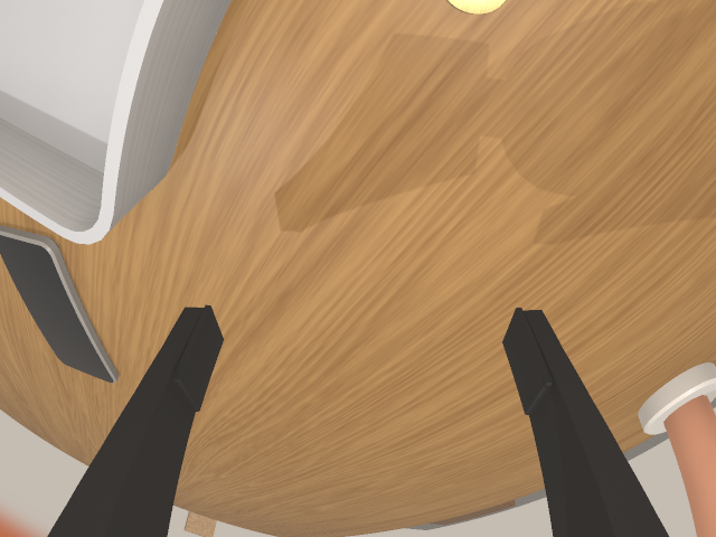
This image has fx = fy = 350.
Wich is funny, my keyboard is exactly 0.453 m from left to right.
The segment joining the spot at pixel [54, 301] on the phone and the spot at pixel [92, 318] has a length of 0.03 m.
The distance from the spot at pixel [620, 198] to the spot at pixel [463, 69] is 0.084 m.
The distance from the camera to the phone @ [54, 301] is 0.168 m.
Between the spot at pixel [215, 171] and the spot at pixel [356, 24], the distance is 0.072 m.
